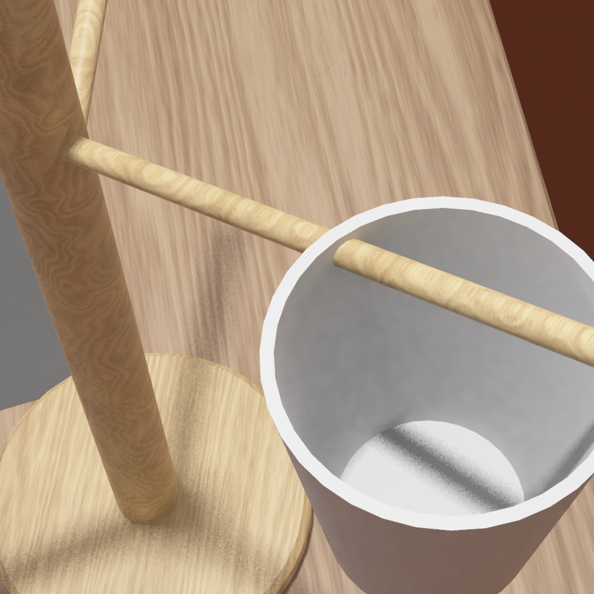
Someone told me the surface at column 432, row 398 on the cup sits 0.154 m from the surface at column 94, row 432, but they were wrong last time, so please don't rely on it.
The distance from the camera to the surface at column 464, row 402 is 0.392 m.
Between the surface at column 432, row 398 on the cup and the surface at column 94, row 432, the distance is 0.185 m.
